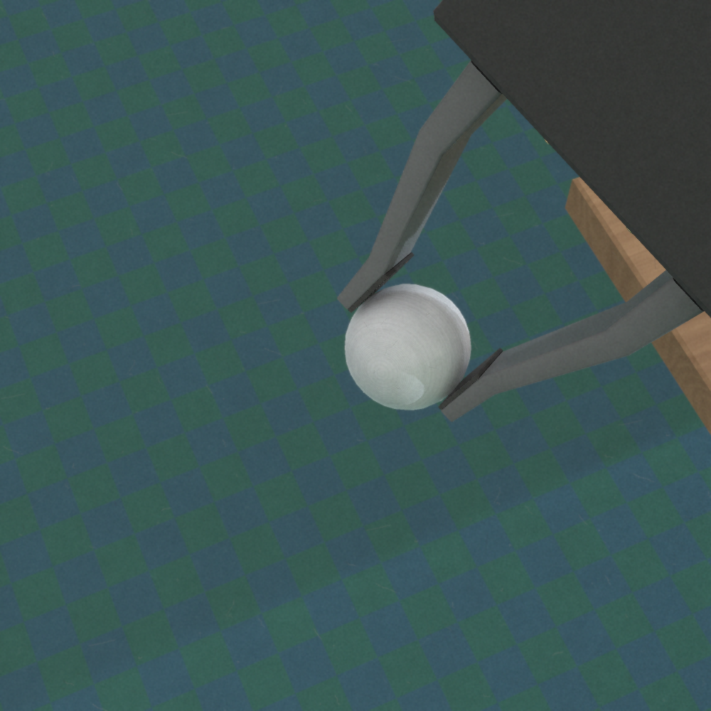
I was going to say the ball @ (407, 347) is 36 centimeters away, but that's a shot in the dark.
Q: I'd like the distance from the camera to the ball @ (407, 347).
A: 42 centimeters
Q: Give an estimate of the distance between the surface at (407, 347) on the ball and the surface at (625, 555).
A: 110.9 centimeters
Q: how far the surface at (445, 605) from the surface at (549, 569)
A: 12.5 centimeters
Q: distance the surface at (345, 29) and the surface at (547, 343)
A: 151 centimeters
